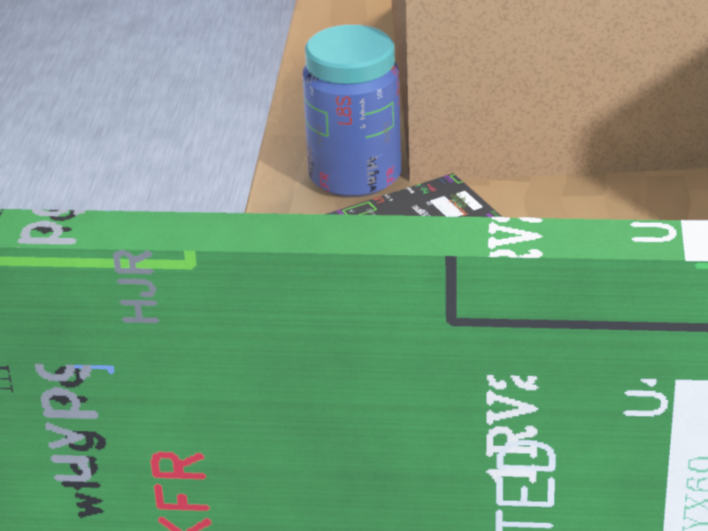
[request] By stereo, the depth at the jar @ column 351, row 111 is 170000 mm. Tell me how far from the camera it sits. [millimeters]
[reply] I think there's been a mix-up: it looks like 1191 mm, not 170000 mm.
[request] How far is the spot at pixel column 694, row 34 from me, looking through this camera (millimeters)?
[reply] 1192 mm.
